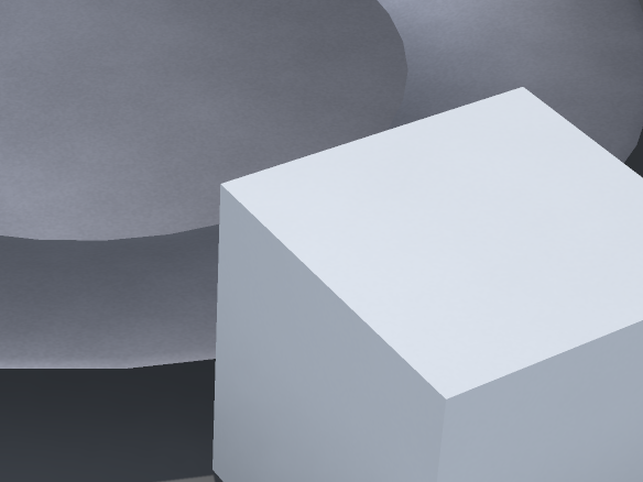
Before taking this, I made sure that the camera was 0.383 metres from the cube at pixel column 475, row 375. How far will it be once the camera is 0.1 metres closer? 0.283 metres.
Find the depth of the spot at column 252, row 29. 0.621 metres.
